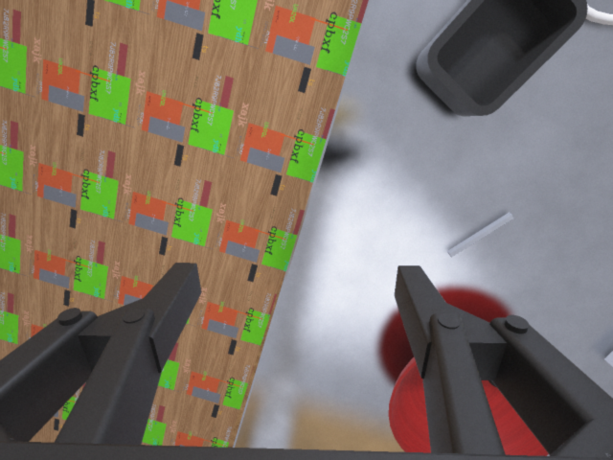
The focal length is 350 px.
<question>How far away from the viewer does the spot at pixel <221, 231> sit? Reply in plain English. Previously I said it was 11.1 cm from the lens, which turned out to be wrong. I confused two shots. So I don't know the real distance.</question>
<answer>133.7 cm.</answer>
